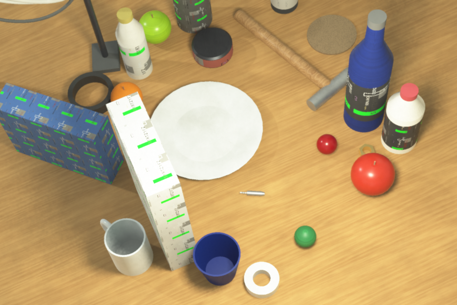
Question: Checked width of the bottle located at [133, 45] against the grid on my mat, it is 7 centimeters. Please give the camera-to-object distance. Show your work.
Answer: True size ≈ 7.0 cm (your figure)
Opposite edges: (119, 46), (146, 39)
Size in pixels = √((146 − 119)² + (46 − 39)²) = 28 px
Focal length ≈ 820 px
Distance from the camera = focal length × true size / size in pixels = 820 × 7.0 / 28 = 205.0 cm
